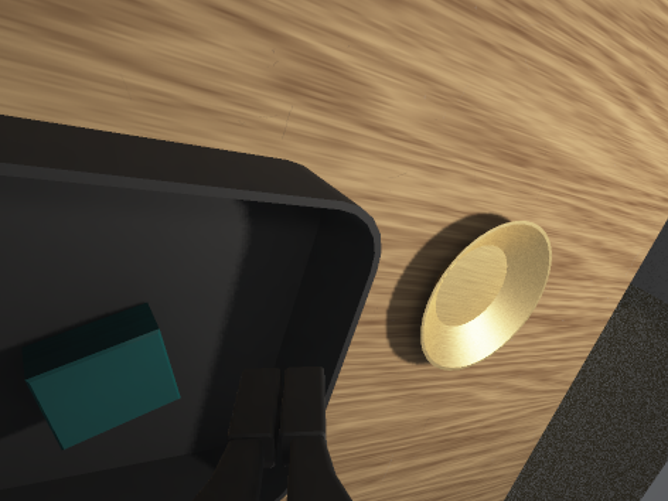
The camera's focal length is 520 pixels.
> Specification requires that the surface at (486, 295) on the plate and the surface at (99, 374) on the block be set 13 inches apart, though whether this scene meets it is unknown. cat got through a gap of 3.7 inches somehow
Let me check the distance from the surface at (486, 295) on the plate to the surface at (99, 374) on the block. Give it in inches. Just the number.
13.1
